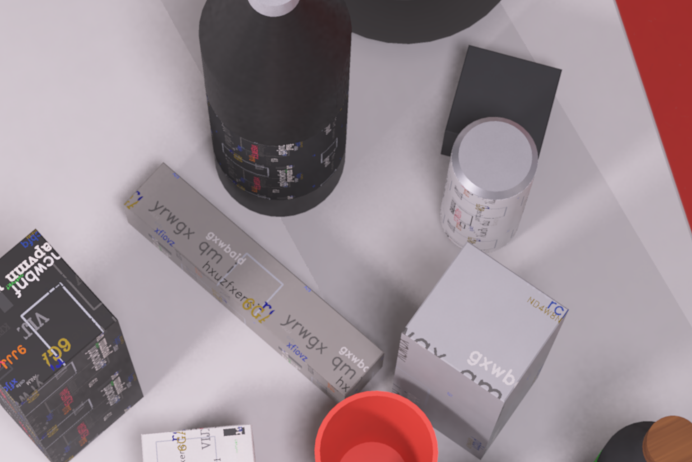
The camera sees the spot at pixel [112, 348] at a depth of 134 centimetres.
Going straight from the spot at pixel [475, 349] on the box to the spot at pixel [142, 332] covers 28 centimetres.
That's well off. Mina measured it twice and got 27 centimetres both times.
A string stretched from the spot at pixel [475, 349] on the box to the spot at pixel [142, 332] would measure 27 centimetres.
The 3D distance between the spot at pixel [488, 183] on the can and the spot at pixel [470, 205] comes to 3 centimetres.
